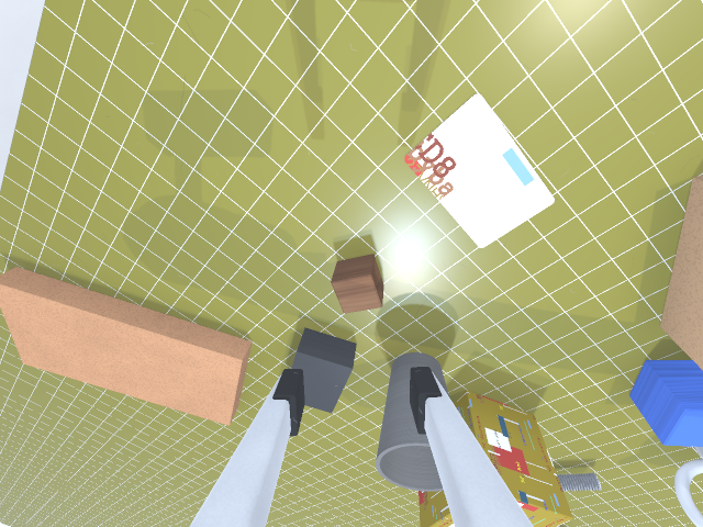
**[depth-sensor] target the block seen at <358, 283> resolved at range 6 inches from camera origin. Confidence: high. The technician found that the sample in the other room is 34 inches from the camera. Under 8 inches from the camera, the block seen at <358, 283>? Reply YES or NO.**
YES

